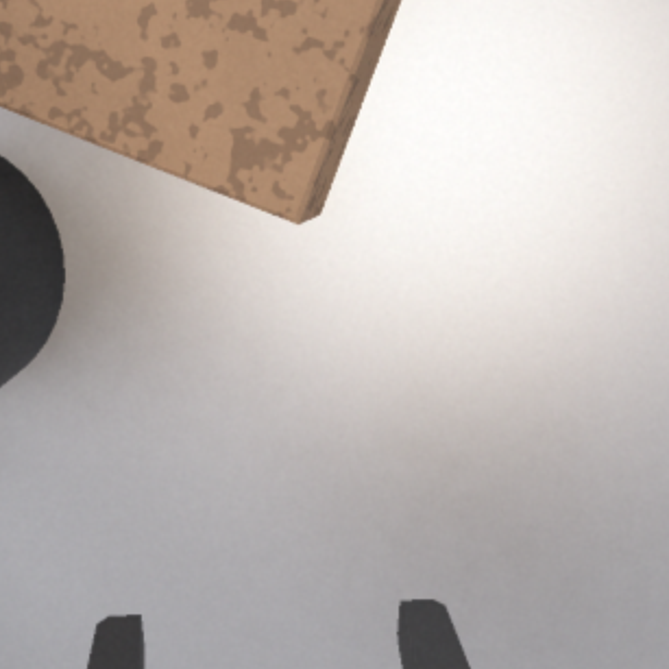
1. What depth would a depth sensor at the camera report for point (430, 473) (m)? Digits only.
0.198
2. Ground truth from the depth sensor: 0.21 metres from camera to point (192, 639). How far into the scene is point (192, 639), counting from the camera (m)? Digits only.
0.21
